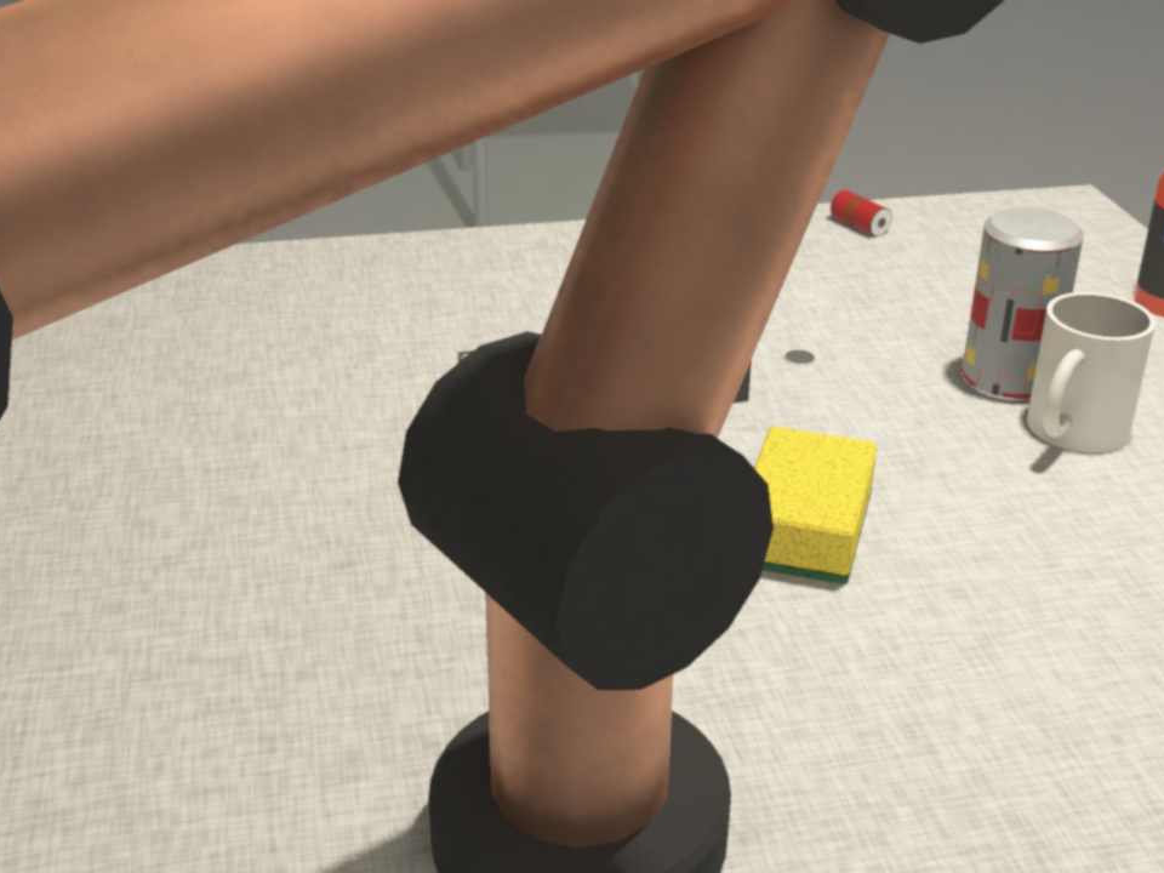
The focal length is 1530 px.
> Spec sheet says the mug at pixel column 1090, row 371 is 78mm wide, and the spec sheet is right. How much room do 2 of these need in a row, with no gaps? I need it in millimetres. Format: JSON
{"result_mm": 156}
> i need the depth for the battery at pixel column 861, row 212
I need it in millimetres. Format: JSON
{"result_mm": 1546}
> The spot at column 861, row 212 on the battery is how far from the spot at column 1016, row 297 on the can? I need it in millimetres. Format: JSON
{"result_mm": 357}
